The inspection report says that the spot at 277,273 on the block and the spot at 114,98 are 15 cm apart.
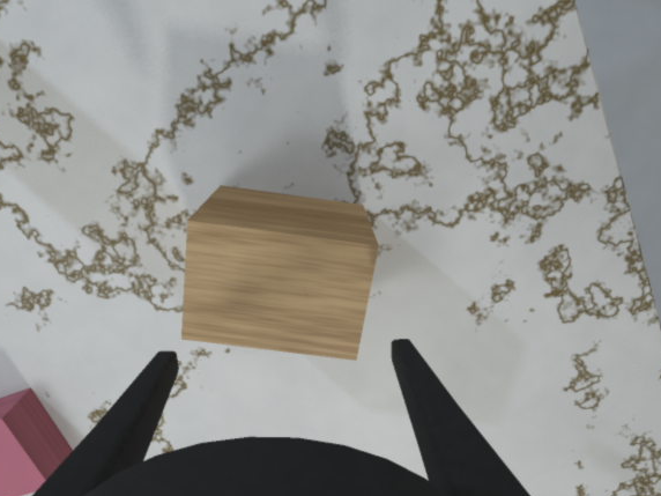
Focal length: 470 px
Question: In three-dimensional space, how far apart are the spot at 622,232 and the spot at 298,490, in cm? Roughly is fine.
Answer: 31

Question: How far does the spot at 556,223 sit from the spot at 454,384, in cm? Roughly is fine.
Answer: 13

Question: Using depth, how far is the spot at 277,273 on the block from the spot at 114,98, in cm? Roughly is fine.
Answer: 15

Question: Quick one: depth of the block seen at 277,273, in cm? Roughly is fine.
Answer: 23

